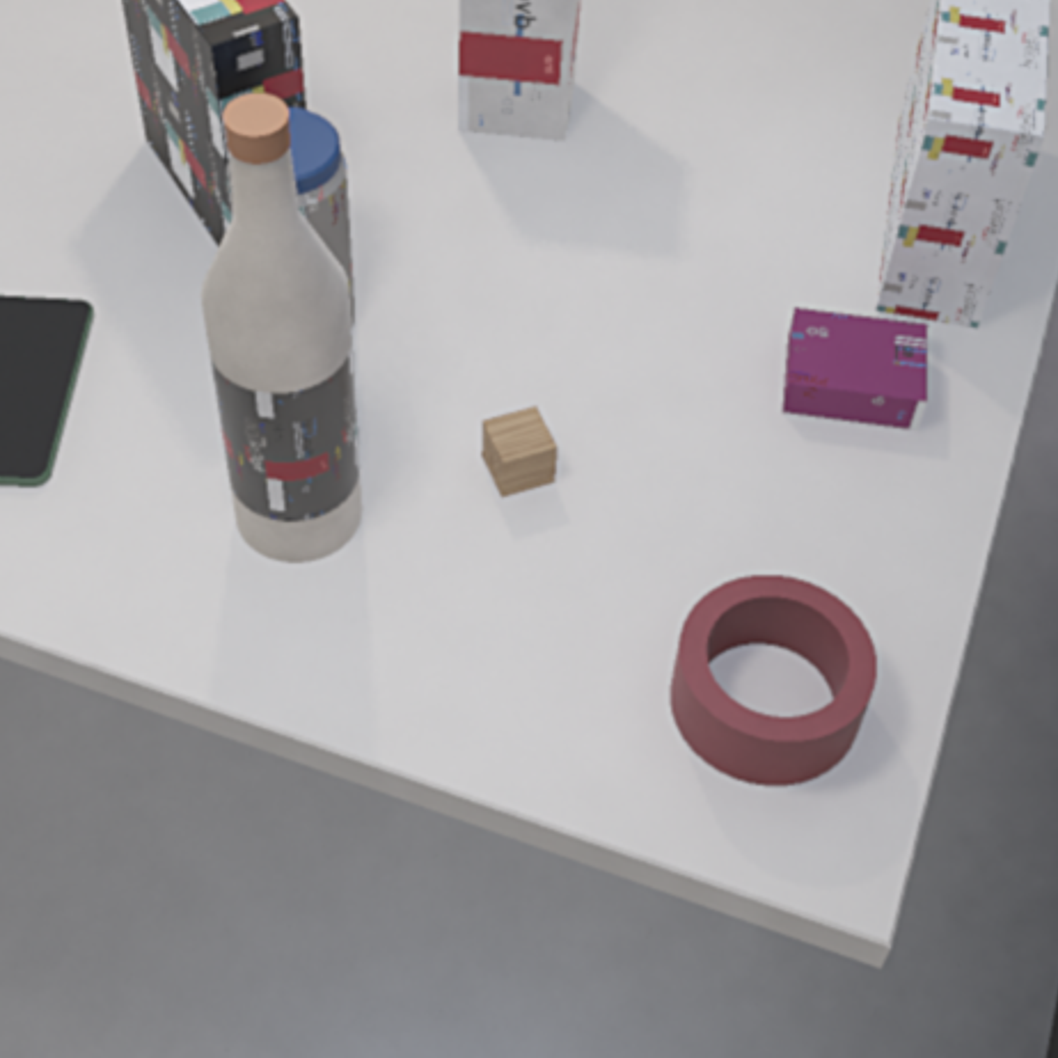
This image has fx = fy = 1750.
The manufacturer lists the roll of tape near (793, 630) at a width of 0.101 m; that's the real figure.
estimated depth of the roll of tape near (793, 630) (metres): 0.978
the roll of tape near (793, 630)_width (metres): 0.101
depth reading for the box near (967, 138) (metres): 1.034
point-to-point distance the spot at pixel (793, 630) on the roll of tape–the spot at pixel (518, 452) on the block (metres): 0.191
